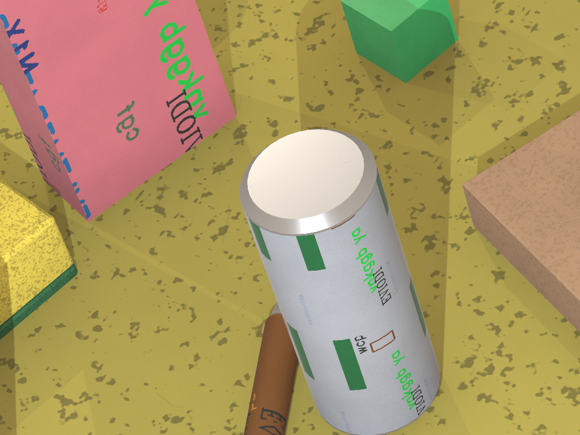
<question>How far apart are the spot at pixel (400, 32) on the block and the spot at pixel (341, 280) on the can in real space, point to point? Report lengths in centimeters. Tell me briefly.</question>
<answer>Straight line: 21.5 cm.</answer>
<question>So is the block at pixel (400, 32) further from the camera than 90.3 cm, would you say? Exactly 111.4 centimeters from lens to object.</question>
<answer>Yes</answer>
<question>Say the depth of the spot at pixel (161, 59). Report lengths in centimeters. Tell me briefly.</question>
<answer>109.7 cm.</answer>
